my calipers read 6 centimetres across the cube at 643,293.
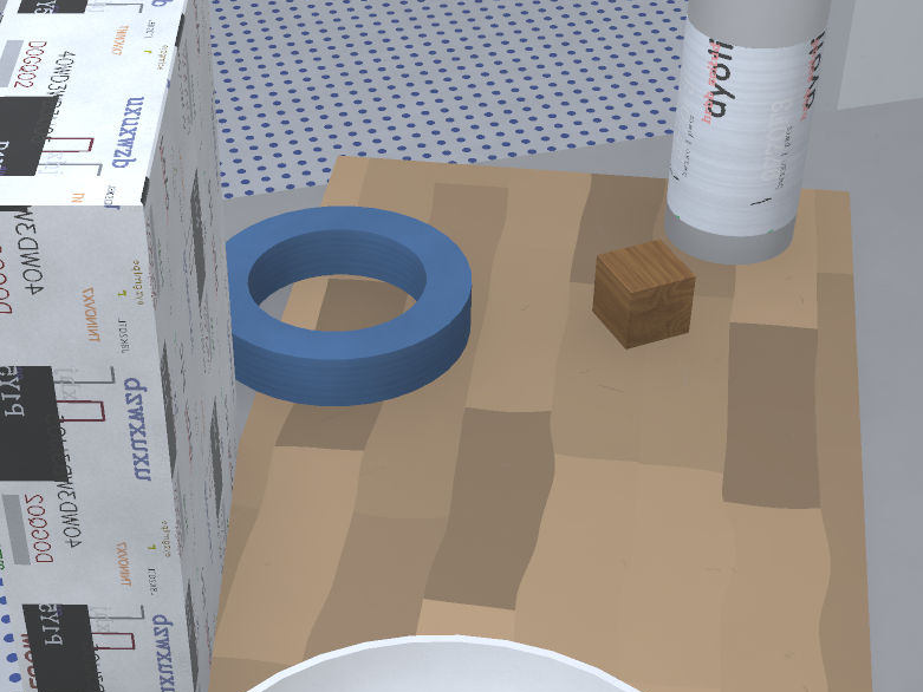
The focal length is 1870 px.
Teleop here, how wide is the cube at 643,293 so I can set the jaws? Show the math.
Real size ≈ 6.0 cm (given)
No estimate is needed, so the answer is 6.0 cm.
